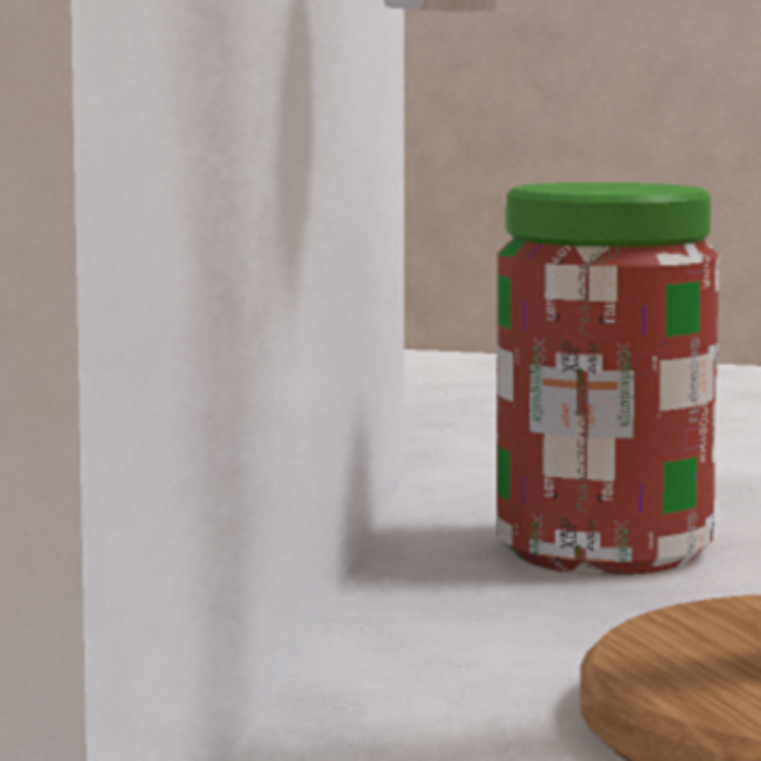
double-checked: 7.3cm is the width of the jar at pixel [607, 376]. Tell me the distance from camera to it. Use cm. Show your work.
Actual size = 7.3 cm (your figure)
Edge pixels: (497, 379), (715, 379)
Apparent size = 715 - 497 = 218 px
Focal length: about 1840 px
Depth = focal length * actual size / apparent size = 1840 * 7.3 / 218 = 61.6 cm
